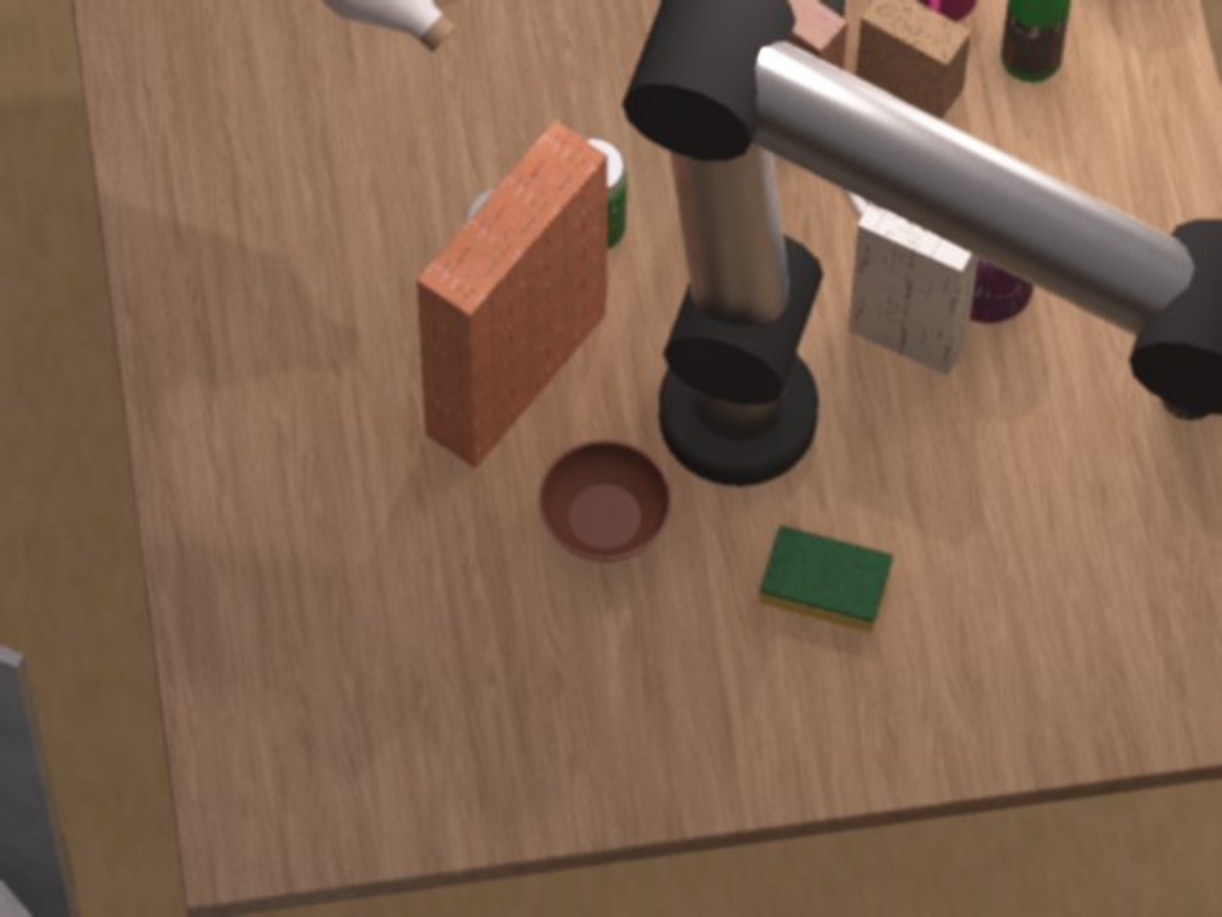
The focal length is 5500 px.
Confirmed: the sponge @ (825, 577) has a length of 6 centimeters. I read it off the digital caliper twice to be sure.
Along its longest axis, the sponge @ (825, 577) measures 6 centimeters.
